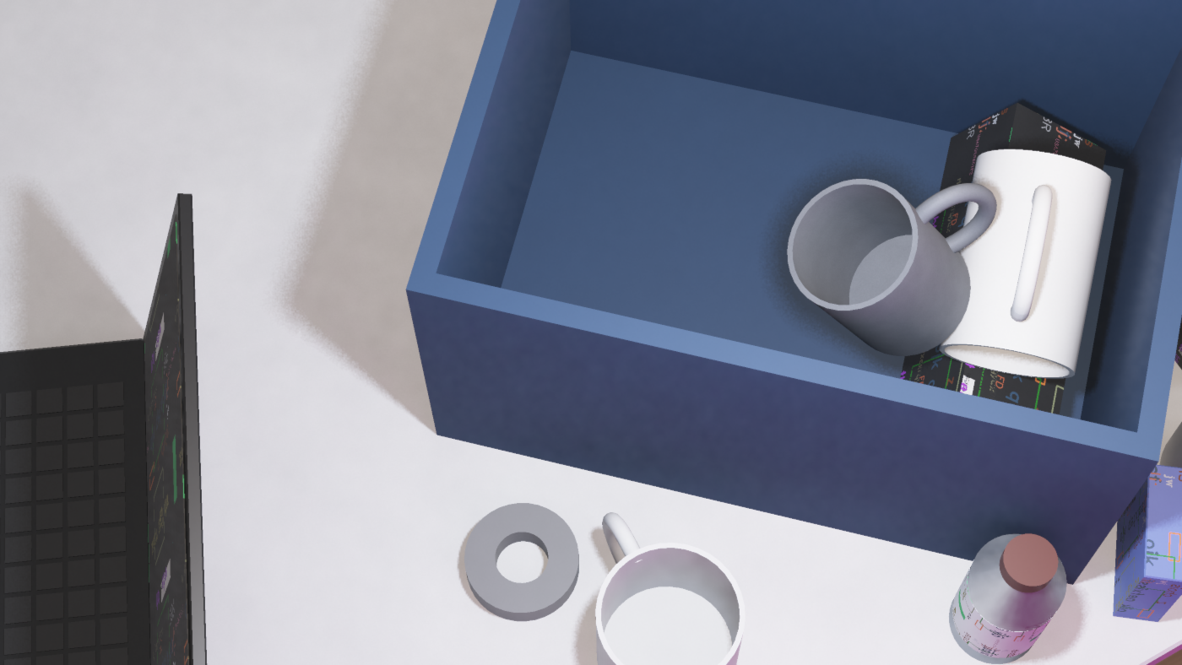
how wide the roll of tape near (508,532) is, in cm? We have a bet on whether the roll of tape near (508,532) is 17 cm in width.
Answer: 7 cm
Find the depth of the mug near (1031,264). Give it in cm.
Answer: 114 cm
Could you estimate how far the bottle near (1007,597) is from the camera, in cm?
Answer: 118 cm
